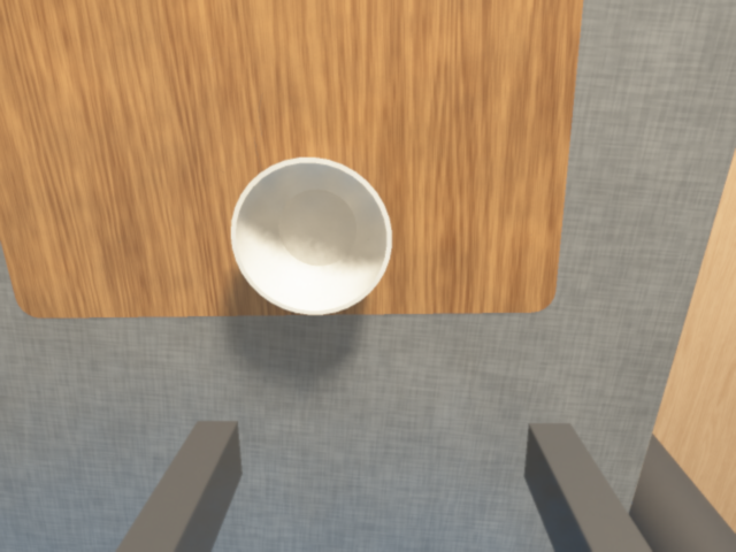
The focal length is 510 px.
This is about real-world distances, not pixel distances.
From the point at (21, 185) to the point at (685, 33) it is 44.8cm.
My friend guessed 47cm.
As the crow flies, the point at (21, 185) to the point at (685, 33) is 44.8cm.
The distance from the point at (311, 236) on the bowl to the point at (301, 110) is 8.4cm.
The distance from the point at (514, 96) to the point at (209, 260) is 23.7cm.
